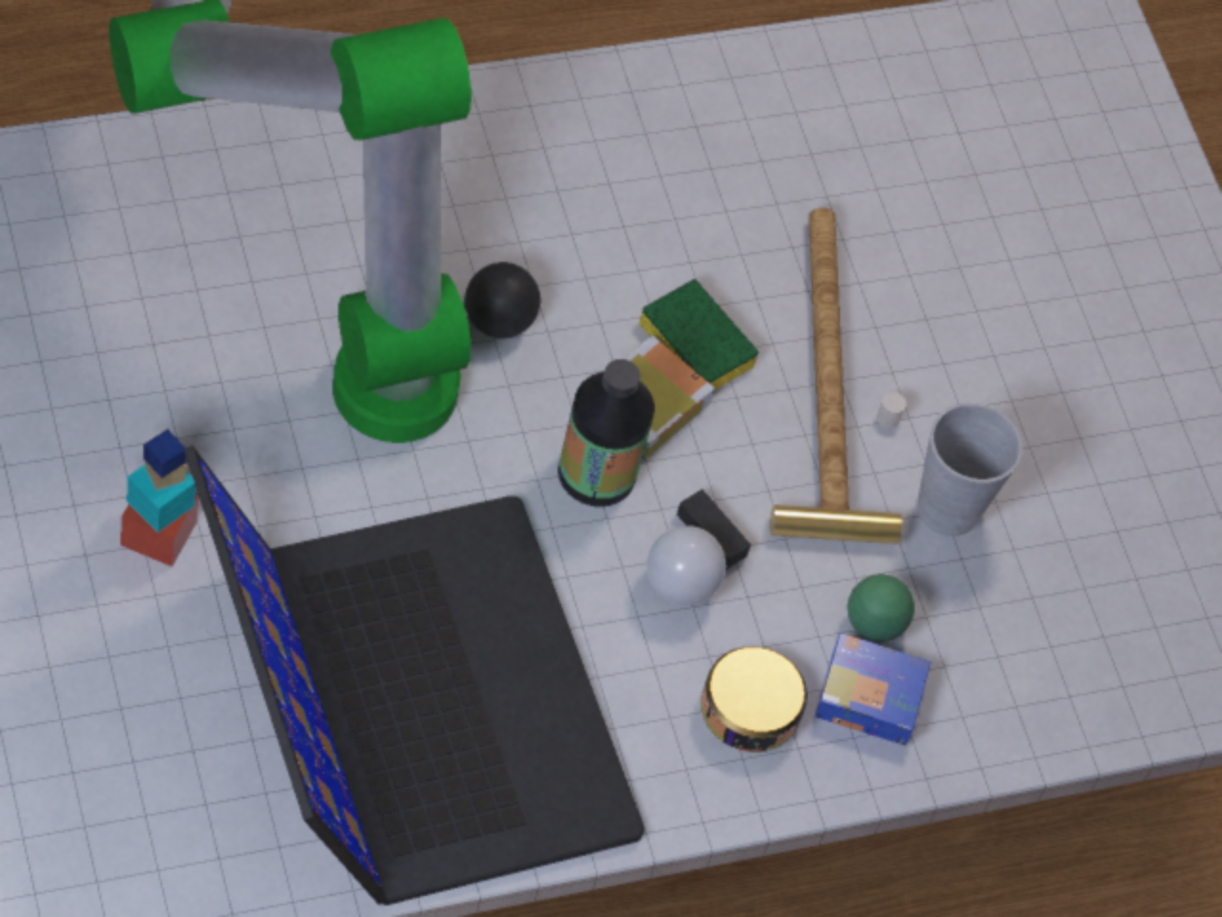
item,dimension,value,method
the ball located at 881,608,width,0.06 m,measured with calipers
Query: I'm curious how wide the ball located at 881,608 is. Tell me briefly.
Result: 0.06 m
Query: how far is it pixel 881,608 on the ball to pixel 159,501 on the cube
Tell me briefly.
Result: Straight line: 0.67 m.
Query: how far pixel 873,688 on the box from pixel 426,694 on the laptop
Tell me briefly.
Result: Straight line: 0.41 m.
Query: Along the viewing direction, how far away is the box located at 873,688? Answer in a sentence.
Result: The camera is 3.25 m from the box located at 873,688.
